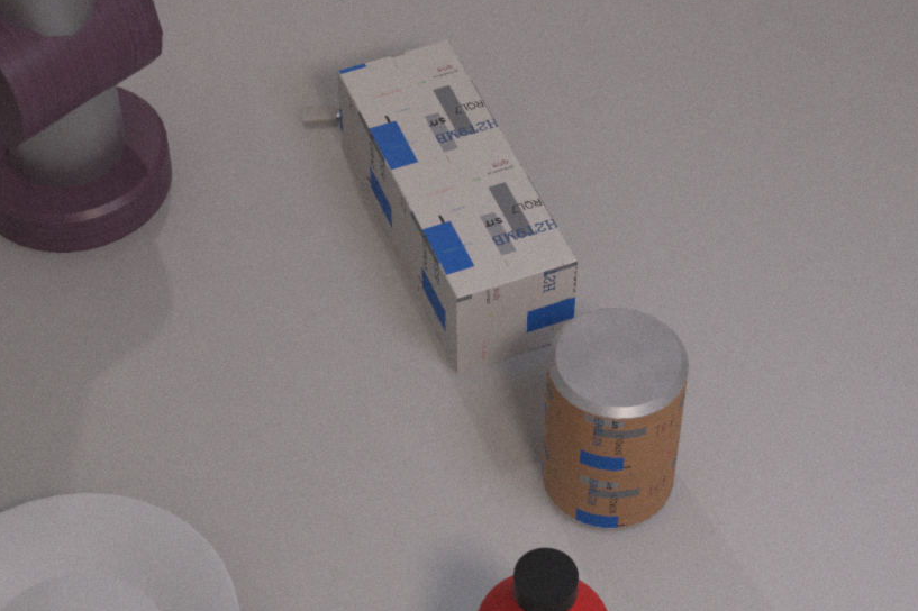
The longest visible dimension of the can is 12.6 centimetres.
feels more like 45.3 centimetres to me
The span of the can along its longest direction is 12.6 centimetres.
